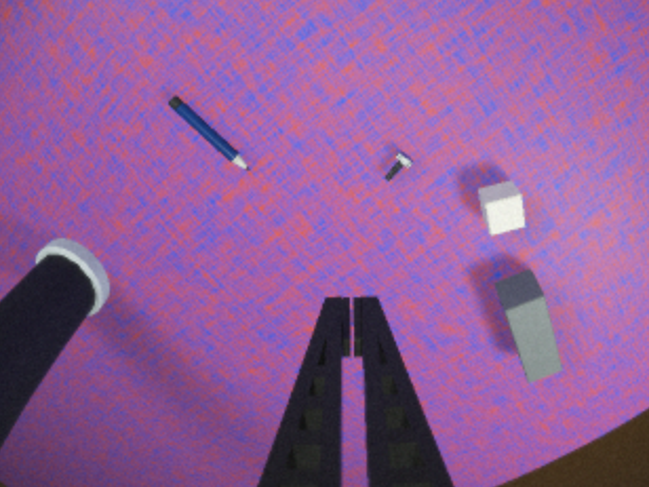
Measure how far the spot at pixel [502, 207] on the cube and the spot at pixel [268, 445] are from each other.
about 440 mm
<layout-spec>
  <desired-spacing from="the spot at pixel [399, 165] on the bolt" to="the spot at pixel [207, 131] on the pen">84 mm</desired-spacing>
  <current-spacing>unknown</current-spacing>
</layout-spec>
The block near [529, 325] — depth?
about 377 mm
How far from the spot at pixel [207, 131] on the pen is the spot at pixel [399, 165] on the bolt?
about 155 mm
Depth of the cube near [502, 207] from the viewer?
about 335 mm
